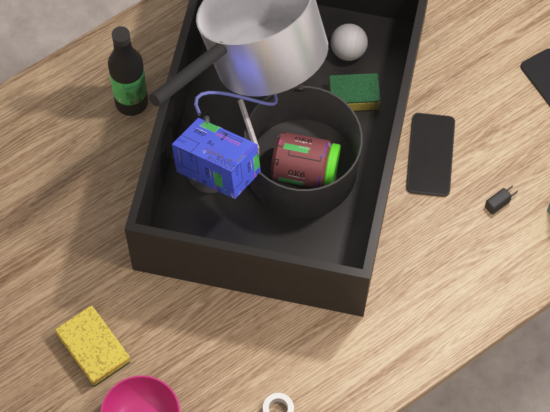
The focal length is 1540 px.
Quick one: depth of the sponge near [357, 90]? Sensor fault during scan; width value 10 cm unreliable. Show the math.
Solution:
True size ≈ 8.1 cm
Endpoints: (333, 93), (379, 91)
Apparent size = sqrt((379 - 333)^2 + (93 - 91)^2) = 46 px
Depth = focal length * true size / apparent size = 1540 * 8.1 / 46 = 271.2 cm
